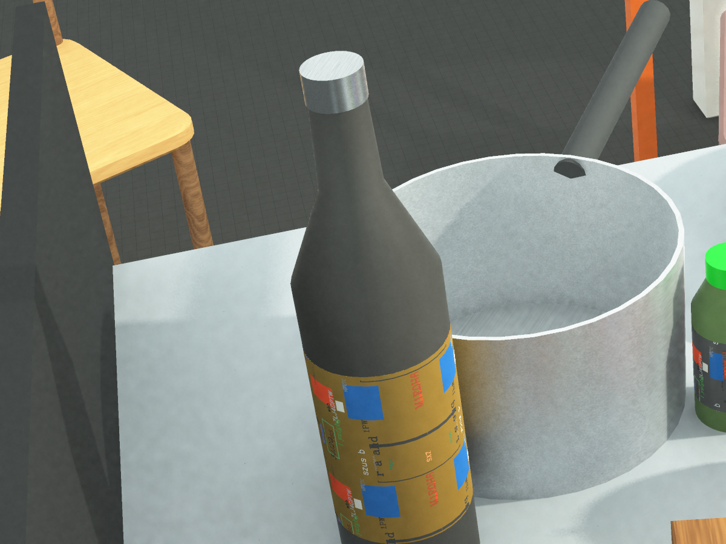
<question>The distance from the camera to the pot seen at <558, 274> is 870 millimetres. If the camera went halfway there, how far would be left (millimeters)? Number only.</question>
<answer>435</answer>
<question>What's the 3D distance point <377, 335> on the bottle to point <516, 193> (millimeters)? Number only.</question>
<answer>229</answer>
